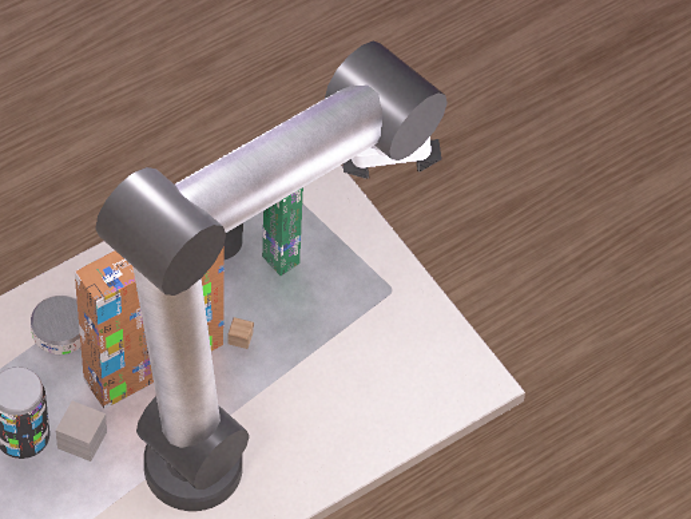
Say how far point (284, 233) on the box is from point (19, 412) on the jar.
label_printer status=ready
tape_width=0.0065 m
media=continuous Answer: 0.48 m
